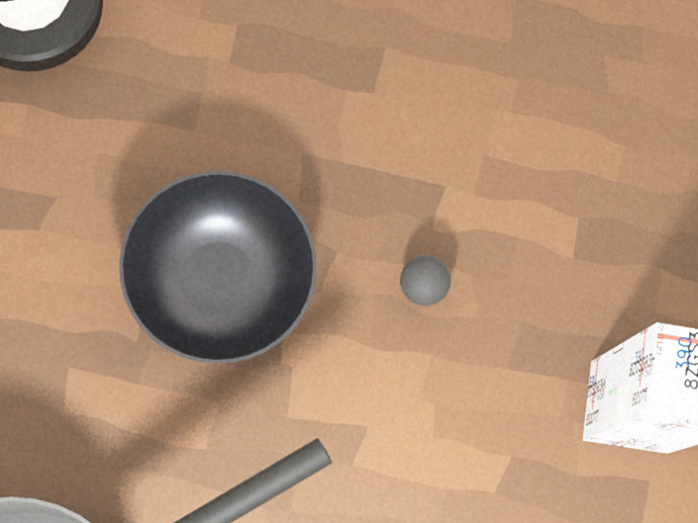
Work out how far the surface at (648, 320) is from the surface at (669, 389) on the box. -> 22.5 centimeters.
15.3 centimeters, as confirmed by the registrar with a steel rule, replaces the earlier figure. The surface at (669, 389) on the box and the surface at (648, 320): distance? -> 15.3 centimeters.
